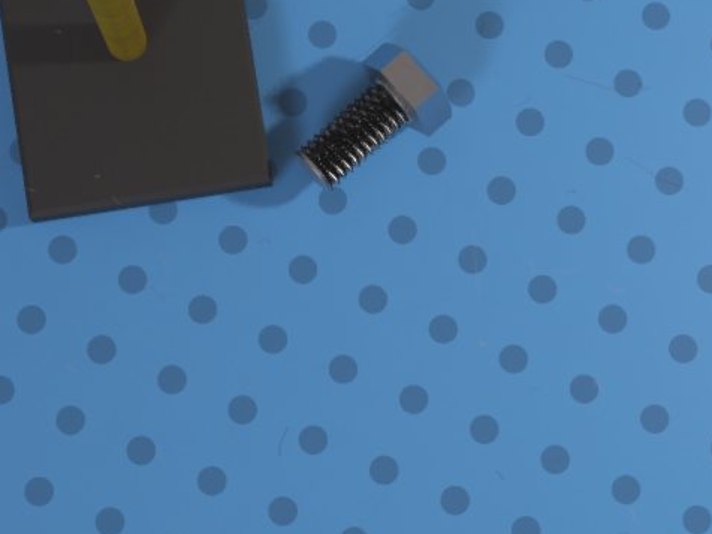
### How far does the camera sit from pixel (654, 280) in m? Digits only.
0.632

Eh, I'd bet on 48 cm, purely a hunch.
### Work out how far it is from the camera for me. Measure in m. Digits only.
0.632

